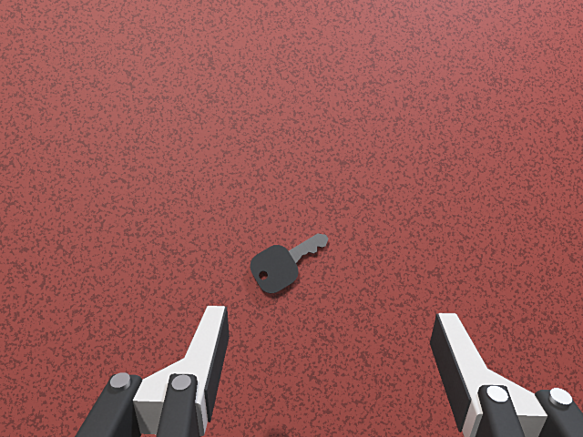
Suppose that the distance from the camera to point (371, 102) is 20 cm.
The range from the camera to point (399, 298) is 18 cm.
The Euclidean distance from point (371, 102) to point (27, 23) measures 16 cm.
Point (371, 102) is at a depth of 20 cm.
